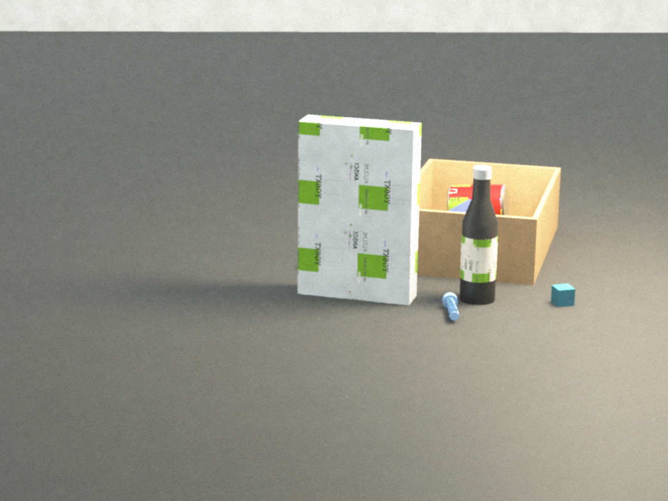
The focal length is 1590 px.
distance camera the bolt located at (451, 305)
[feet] approx. 8.6 feet
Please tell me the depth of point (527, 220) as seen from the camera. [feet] approx. 9.1 feet
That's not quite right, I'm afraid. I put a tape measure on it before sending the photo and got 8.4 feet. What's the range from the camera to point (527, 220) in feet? 8.4 feet
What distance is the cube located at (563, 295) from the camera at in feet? approx. 8.1 feet
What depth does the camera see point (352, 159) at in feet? approx. 8 feet
